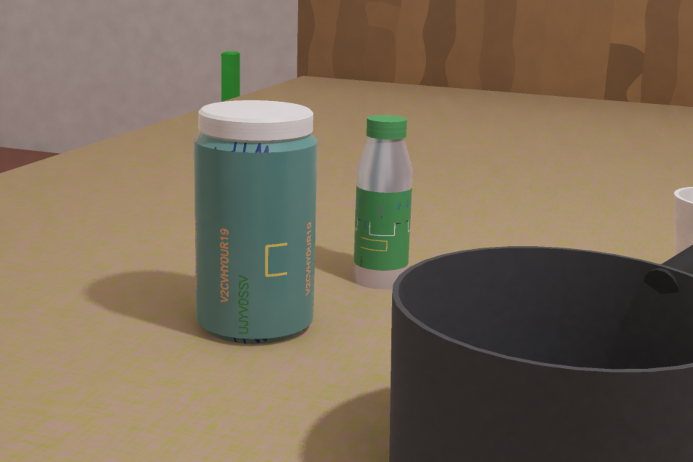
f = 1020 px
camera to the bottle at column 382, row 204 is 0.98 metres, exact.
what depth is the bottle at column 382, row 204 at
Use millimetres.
980 mm.
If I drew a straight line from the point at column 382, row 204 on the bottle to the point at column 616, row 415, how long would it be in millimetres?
472 mm.
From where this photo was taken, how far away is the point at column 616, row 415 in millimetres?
537 mm.
